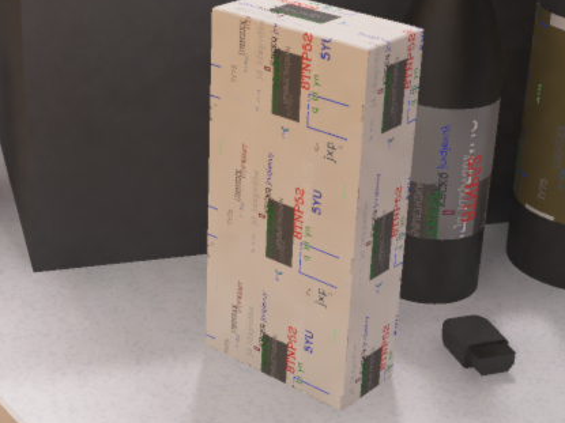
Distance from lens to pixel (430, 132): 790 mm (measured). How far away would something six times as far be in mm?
4740 mm
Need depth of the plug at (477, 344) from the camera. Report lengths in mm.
765 mm
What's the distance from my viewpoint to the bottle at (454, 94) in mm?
777 mm
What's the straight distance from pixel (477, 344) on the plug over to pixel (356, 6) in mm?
255 mm
